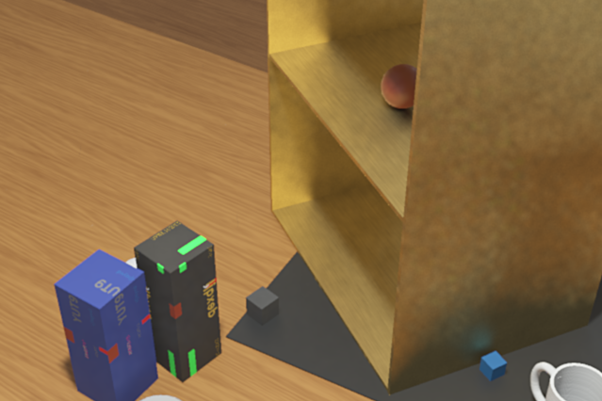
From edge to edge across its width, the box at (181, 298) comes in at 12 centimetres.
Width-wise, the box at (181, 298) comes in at 12 centimetres.
